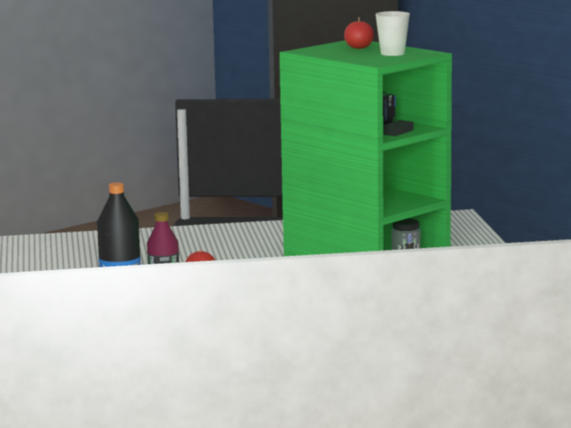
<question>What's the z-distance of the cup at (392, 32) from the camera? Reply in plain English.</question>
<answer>It's roughly 3.84 metres from the lens.</answer>
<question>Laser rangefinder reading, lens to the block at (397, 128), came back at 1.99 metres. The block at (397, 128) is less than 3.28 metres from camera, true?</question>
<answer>Yep</answer>
